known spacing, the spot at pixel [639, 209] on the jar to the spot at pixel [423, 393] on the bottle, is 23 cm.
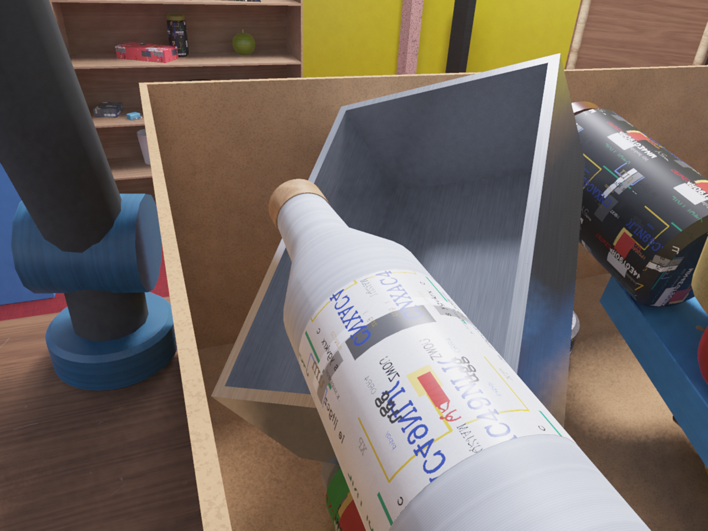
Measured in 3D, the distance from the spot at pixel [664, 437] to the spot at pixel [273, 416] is 27.7 cm.
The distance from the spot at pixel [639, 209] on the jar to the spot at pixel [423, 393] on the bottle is 23 cm.
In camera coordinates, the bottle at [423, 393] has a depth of 12.6 cm.
